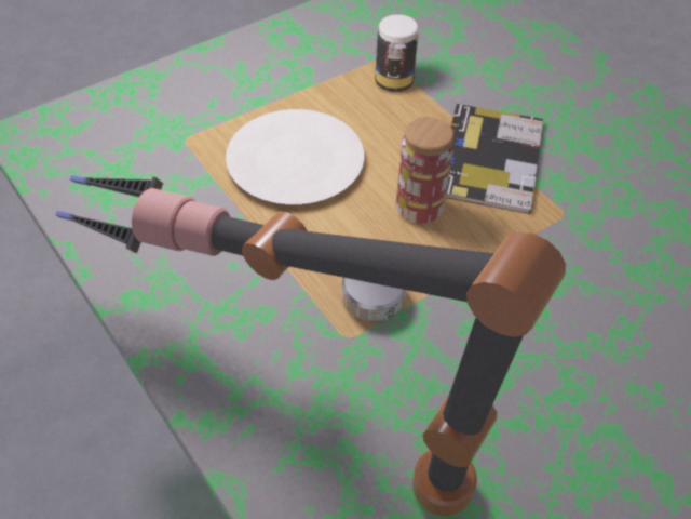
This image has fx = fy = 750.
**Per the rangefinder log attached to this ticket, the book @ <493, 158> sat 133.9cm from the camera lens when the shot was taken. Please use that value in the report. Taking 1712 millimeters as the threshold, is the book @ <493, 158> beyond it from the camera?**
No.

